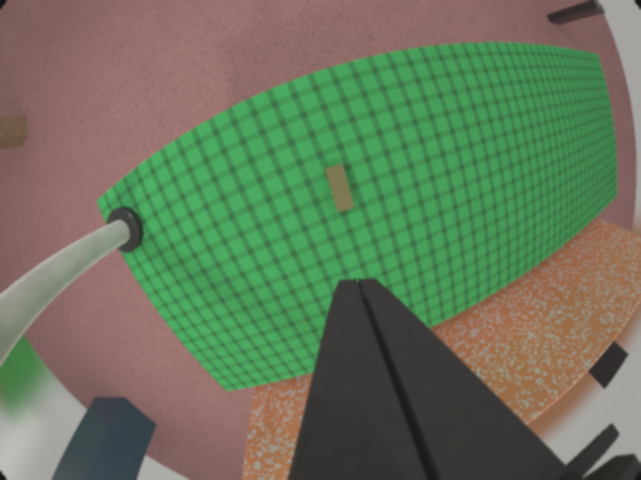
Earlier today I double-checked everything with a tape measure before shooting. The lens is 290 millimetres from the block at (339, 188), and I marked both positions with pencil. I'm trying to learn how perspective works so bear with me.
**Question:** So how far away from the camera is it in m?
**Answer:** 0.29 m

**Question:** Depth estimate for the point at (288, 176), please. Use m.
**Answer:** 0.292 m

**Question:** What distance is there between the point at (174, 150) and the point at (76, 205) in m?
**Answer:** 1.155 m

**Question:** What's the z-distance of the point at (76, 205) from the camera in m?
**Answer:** 0.787 m

